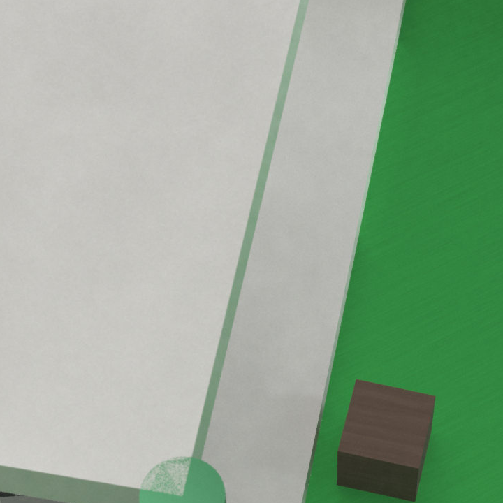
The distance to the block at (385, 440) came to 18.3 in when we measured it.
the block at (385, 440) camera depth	18.3 in
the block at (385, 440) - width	0.8 in
